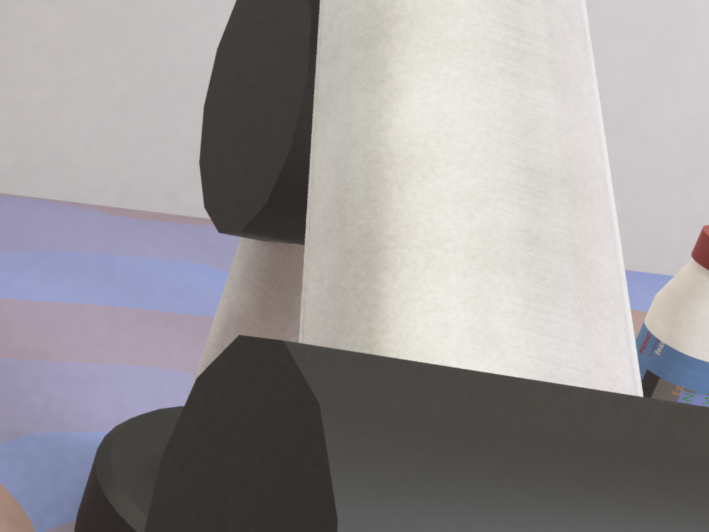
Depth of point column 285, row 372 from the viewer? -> about 246 millimeters
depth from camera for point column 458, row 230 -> about 298 millimeters
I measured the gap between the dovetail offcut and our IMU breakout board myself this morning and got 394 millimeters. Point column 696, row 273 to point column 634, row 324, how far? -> about 240 millimeters
